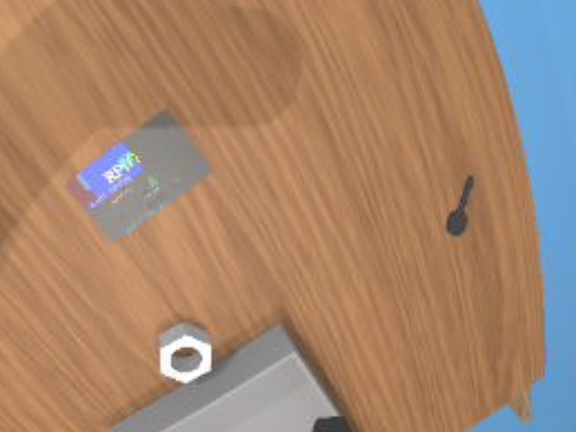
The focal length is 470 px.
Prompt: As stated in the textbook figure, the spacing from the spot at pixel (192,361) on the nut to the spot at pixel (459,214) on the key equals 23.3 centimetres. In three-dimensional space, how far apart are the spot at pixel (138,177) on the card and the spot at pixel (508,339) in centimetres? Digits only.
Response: 37.9

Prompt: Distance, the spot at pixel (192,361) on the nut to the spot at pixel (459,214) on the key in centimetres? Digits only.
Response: 23.3

